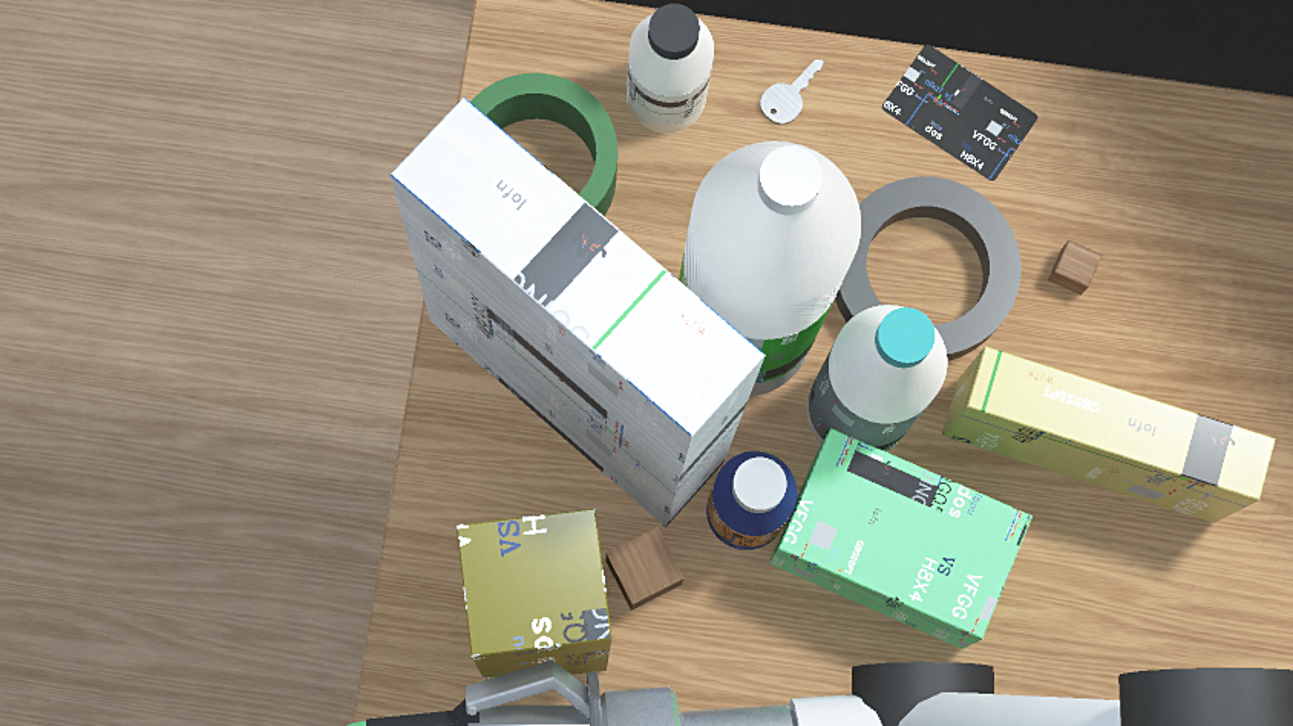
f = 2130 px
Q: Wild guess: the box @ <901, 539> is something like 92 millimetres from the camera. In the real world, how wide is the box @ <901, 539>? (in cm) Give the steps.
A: Depth ≈ 123.7 cm
Opposite edges: (872, 608), (931, 471)
Size in pixels = √((931 - 872)² + (608 - 471)²) = 149 px
Actual size = depth · size in pixels / focal length = 123.7 · 149 / 2130 = 8.7 cm
